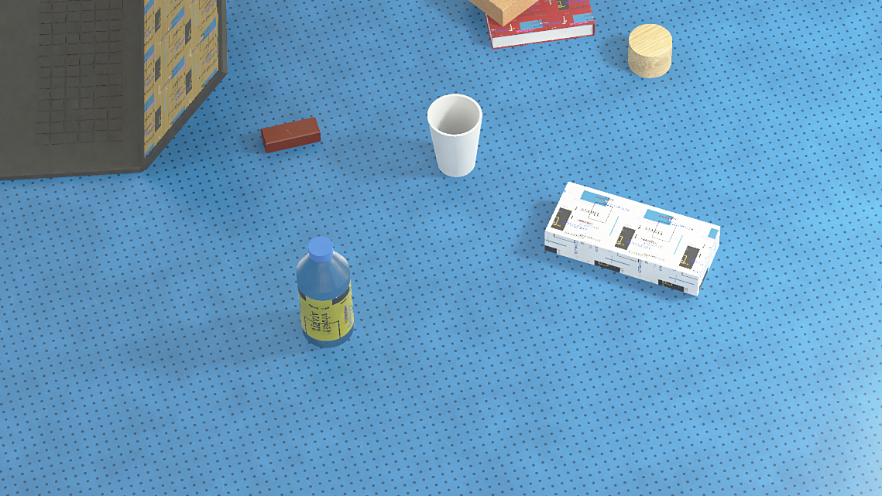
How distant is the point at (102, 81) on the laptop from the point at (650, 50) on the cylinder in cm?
72 centimetres.
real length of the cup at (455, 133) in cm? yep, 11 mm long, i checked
Roughly 11 centimetres. The 11 mm figure must have the wrong number or unit.
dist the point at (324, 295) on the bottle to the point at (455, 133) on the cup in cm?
36 centimetres.
